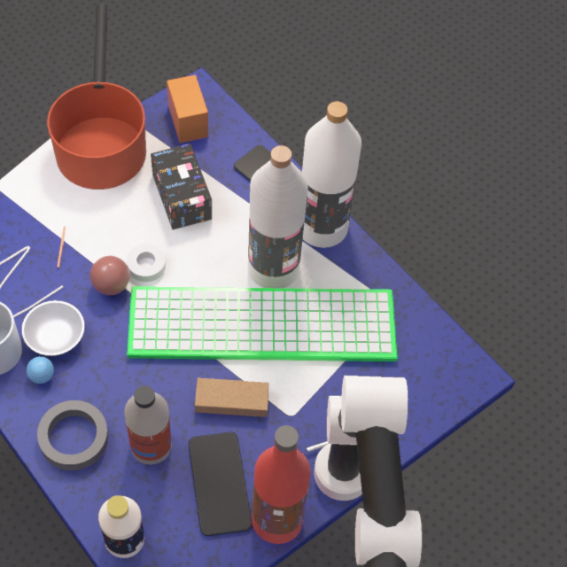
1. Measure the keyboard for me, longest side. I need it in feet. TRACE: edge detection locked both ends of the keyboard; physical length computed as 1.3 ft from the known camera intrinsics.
1.3
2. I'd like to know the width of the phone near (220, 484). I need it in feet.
0.2
